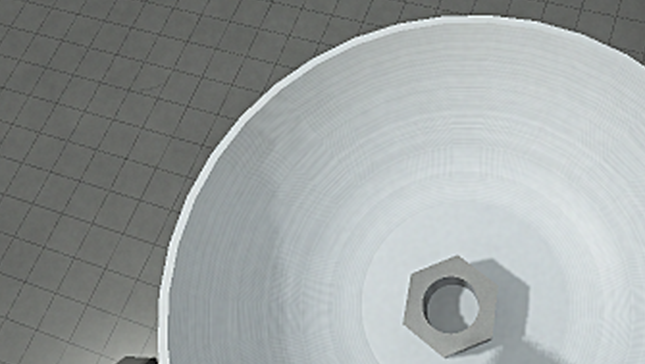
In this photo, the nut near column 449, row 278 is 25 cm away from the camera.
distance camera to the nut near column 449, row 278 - 25 cm
